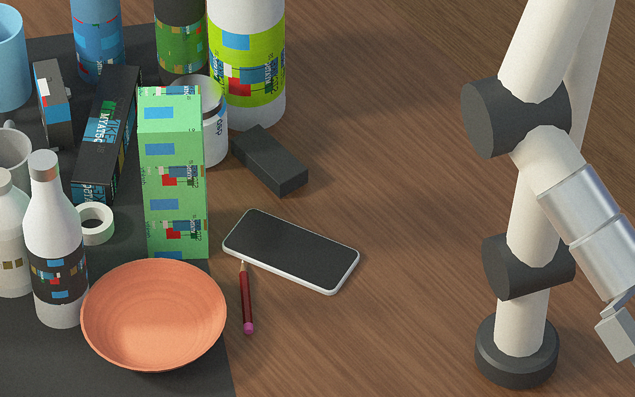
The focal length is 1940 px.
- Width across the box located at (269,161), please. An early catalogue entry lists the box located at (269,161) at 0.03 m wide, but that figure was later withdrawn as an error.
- Around 0.05 m
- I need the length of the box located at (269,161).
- Around 0.1 m
